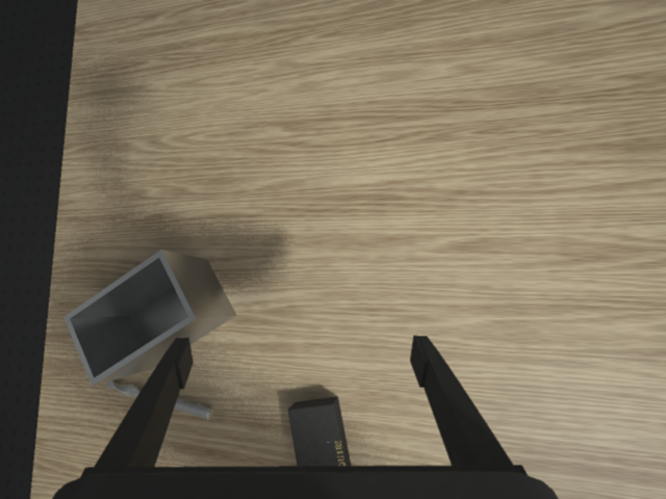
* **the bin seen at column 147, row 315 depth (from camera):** 0.382 m.
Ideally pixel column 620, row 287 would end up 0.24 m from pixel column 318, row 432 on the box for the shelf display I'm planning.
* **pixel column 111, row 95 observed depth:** 0.426 m.
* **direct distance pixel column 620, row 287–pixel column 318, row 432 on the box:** 0.259 m.
